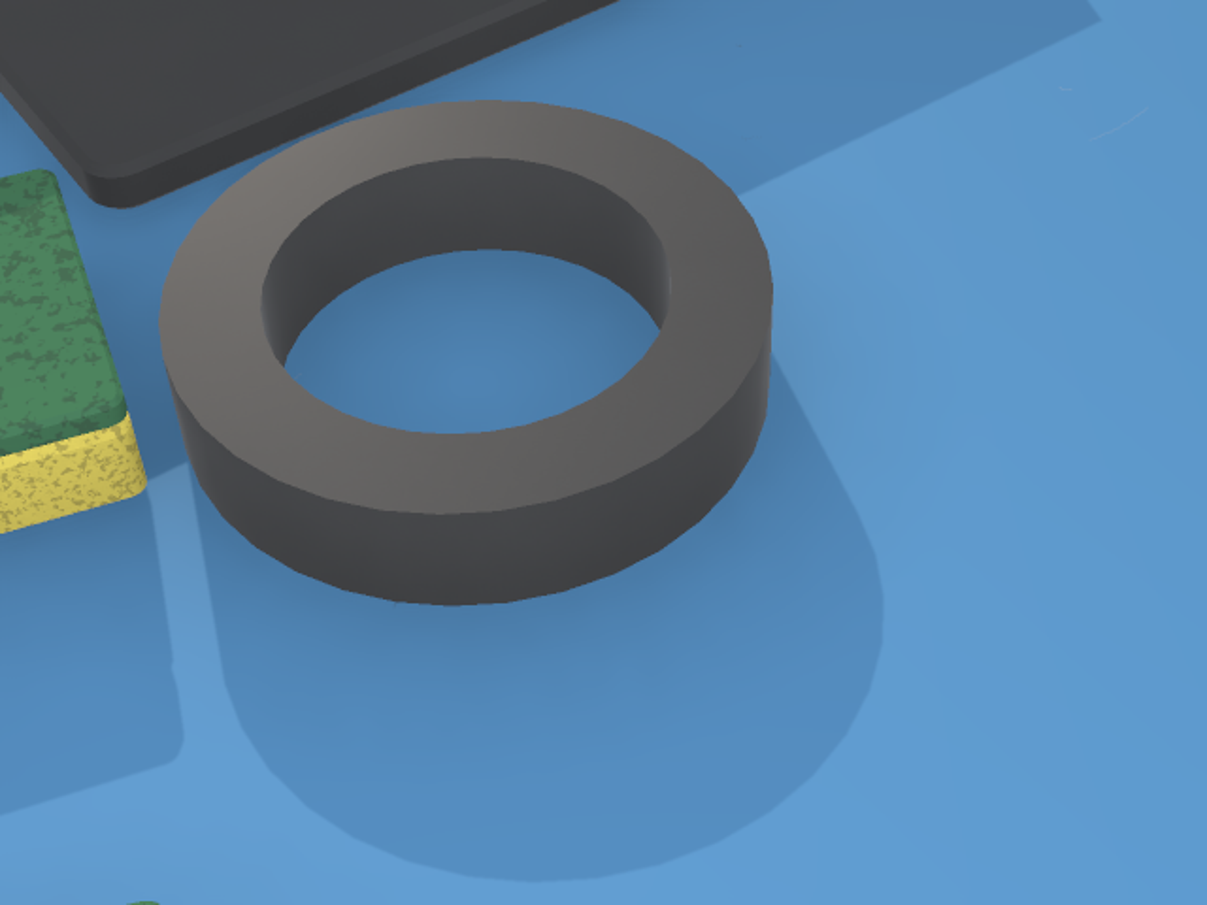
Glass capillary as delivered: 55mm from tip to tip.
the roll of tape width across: 108mm
